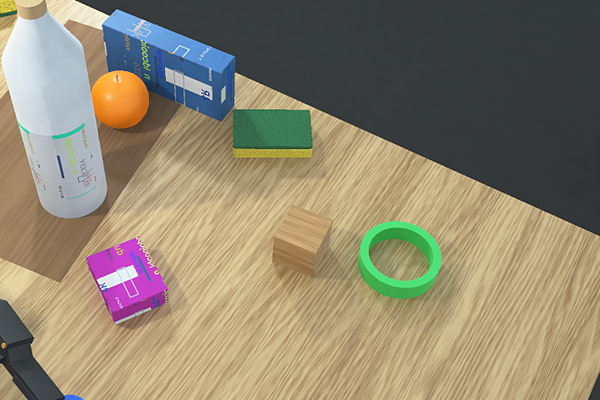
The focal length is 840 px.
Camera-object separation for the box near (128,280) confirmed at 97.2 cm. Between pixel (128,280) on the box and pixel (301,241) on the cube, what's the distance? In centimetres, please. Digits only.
20.5
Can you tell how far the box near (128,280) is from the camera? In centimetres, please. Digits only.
97.2
